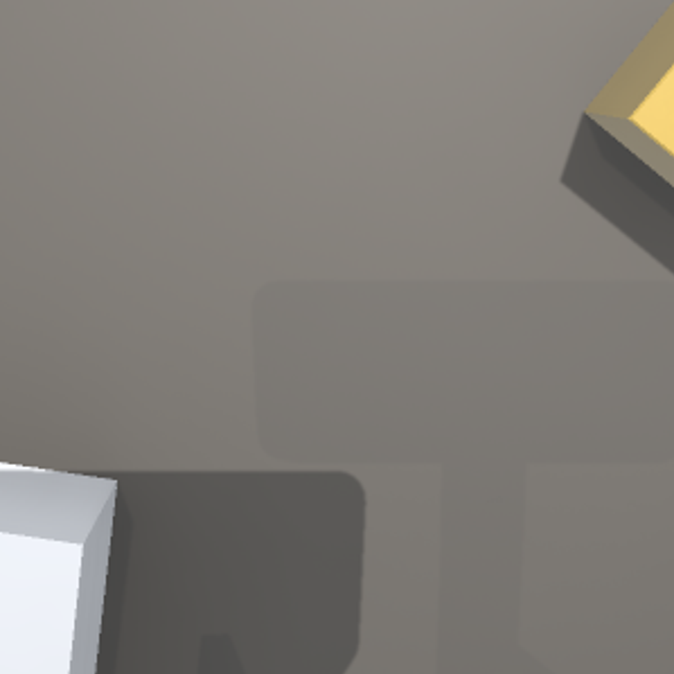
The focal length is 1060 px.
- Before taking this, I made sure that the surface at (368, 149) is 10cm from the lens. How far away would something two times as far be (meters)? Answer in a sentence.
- That would be 0.2m.
